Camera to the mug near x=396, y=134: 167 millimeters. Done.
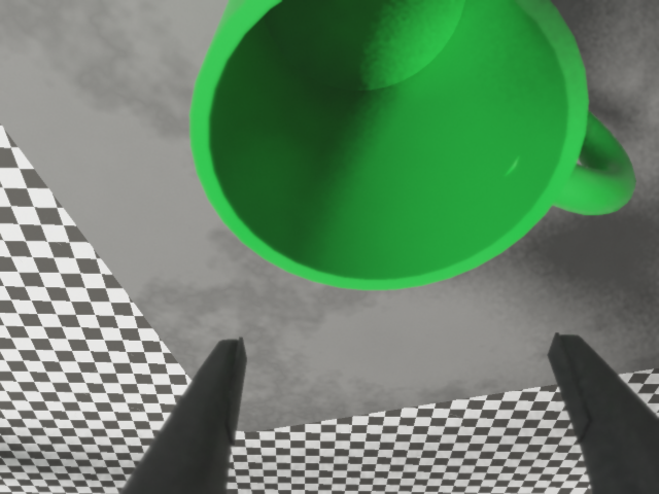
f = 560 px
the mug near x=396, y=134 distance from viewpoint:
167 millimeters
